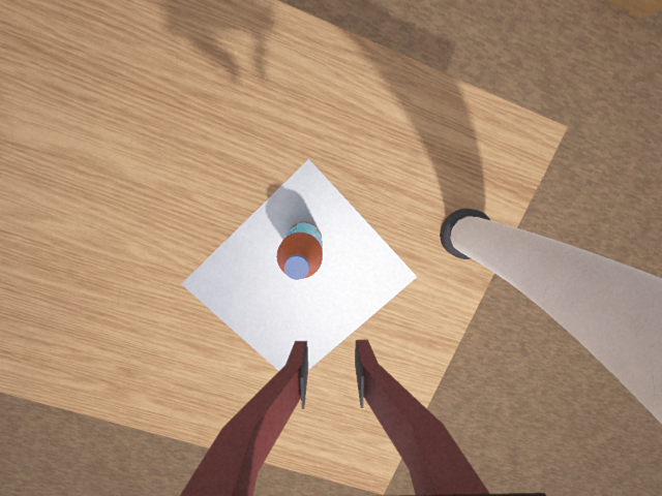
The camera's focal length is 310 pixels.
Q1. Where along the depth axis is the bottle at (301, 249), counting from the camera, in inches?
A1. 15.8 in

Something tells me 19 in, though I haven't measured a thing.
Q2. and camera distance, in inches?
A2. 15.8 in

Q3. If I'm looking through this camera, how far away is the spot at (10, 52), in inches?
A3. 18.7 in

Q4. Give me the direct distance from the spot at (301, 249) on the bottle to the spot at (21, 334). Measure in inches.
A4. 23.3 in

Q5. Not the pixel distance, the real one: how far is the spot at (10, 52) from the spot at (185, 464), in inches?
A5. 72.6 in

